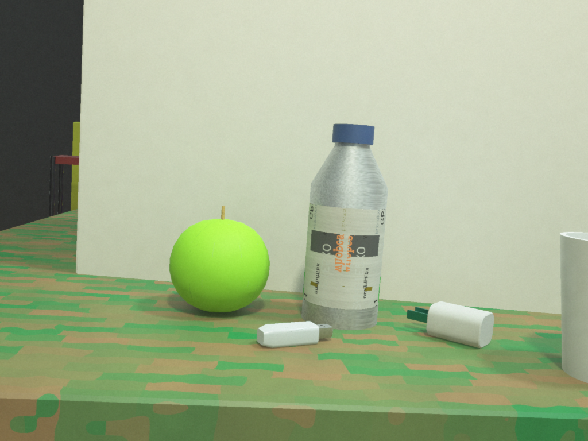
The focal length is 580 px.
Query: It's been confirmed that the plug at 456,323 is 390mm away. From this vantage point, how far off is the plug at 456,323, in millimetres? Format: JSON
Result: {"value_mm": 390}
